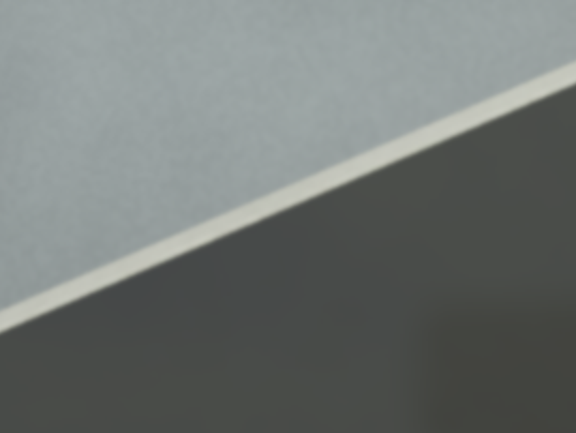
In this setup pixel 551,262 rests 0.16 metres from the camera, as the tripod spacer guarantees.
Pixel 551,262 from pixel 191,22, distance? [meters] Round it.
It comes to 0.06 metres.

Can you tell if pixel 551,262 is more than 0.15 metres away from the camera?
Yes.

